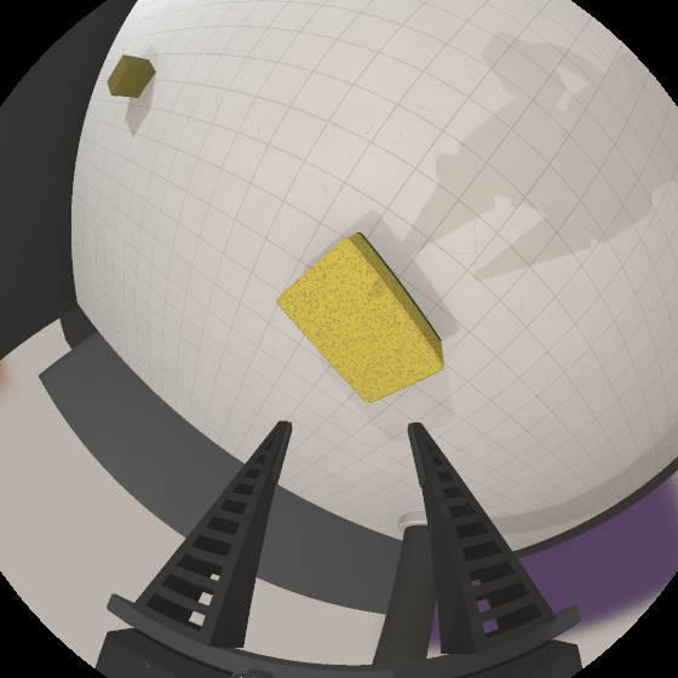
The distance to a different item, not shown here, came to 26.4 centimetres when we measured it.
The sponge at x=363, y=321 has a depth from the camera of 14.9 centimetres.
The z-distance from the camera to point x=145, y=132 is 14.7 centimetres.
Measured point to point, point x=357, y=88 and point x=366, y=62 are 2.4 centimetres apart.
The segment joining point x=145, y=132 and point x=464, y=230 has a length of 31.4 centimetres.
